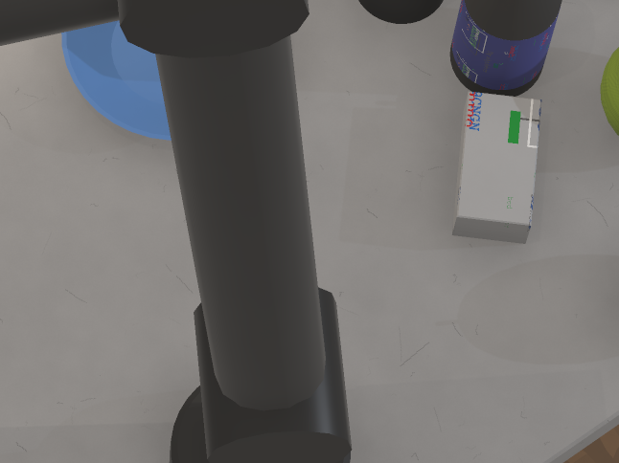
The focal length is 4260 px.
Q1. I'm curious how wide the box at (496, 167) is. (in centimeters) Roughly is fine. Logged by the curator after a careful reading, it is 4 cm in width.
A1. 4 cm

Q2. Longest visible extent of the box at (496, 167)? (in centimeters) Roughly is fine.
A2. approximately 8 cm

